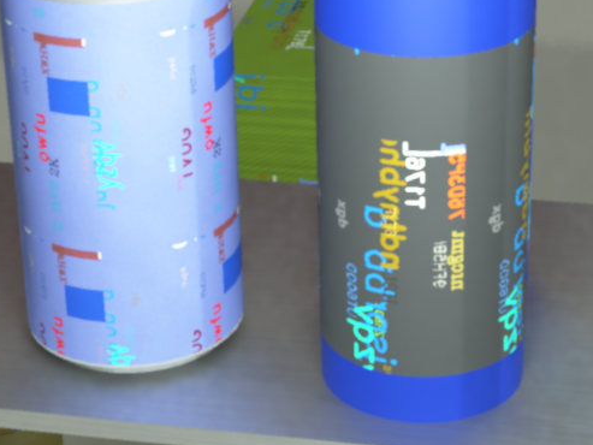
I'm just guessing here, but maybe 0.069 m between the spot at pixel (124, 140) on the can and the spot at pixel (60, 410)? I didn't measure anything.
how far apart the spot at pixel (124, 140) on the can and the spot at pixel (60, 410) Roughly 0.082 m.
